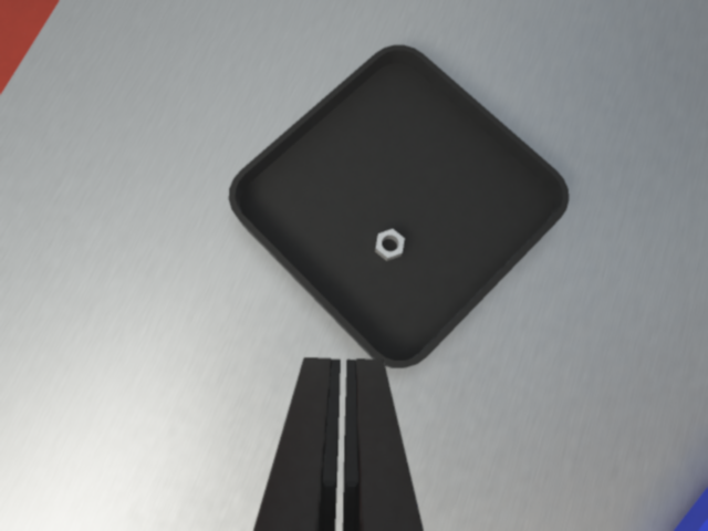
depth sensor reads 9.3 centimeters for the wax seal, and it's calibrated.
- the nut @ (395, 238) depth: 29.8 centimeters
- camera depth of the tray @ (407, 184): 31.2 centimeters
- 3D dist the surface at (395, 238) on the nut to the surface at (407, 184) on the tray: 3.9 centimeters
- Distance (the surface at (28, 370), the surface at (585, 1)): 44.2 centimeters
